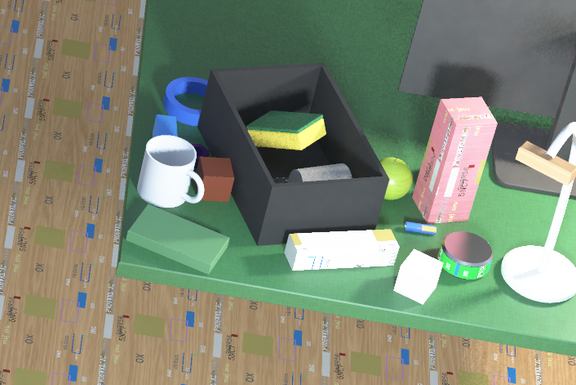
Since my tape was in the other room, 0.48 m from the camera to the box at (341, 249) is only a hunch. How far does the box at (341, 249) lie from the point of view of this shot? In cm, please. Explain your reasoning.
Actual size ≈ 18.0 cm
Endpoints: (285, 252), (398, 246)
Size in the image = sqrt((398 - 285)^2 + (252 - 246)^2) = 113 px
Focal length ≈ 3180 px
Depth = focal length * actual size / size in the image = 3180 * 18.0 / 113 = 506.5 cm
